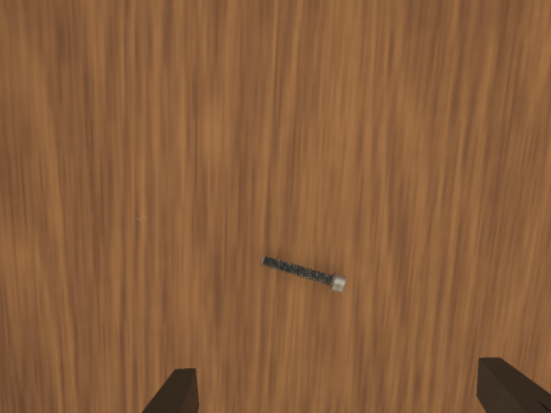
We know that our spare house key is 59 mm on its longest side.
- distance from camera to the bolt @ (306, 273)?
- 167 mm
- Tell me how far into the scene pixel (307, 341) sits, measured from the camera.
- 177 mm
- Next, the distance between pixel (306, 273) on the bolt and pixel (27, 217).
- 96 mm
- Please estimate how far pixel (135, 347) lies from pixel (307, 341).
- 62 mm
